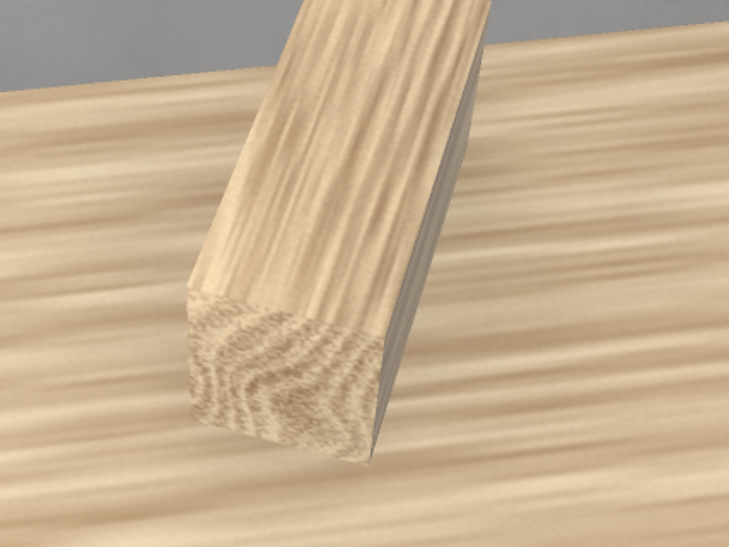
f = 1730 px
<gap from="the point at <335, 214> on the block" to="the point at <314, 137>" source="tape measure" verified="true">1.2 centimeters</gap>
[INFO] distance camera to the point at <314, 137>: 20.7 centimeters
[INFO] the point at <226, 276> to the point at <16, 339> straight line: 4 centimeters
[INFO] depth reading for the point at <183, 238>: 23.2 centimeters
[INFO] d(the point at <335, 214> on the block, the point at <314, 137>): 1.2 centimeters
